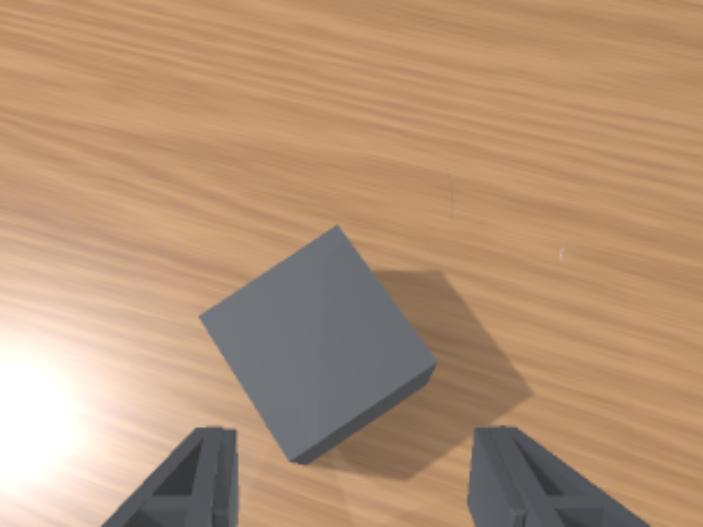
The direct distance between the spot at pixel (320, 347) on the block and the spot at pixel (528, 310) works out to 7.1 centimetres.
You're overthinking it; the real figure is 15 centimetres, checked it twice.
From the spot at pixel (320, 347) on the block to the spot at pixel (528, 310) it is 15 centimetres.
